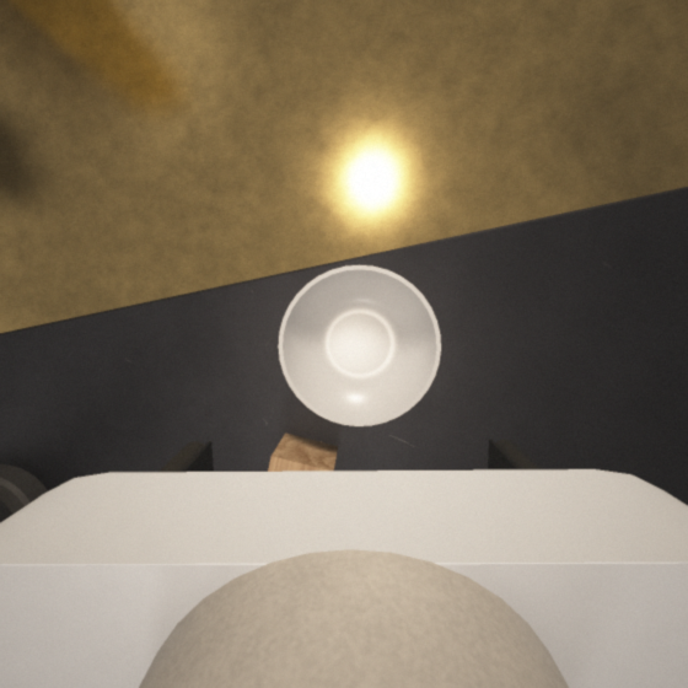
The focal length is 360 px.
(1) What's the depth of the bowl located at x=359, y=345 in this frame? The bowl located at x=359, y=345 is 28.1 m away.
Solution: That 28.1 m doesn't fit this picture. I'd estimate 28.1 centimeters.
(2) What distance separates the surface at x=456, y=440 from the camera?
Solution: roughly 28.9 centimeters
